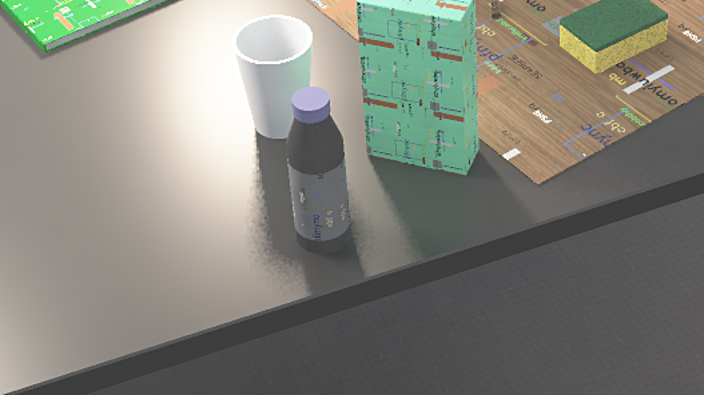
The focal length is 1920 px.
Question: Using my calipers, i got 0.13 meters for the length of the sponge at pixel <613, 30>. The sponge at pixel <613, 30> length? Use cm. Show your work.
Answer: Physical size: about 13.0 cm (given)
No estimate is needed, so the answer is 13.0 cm.
